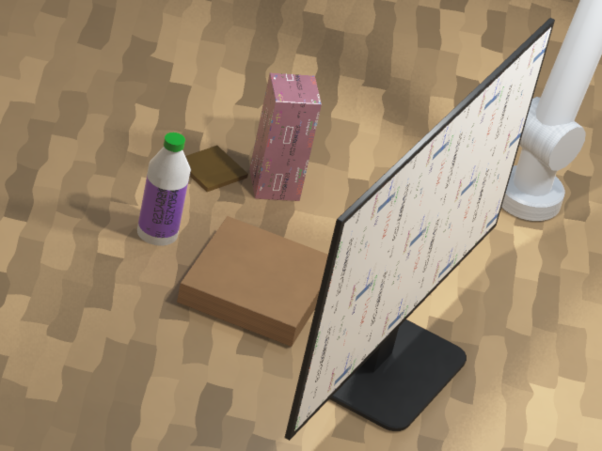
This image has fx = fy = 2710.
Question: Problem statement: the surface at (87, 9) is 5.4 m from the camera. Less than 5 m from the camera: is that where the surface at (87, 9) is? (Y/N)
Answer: N

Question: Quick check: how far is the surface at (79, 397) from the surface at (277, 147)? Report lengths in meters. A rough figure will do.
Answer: It comes to 0.7 m.

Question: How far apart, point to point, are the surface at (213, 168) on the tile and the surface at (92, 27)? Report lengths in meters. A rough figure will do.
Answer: I get 0.5 m.

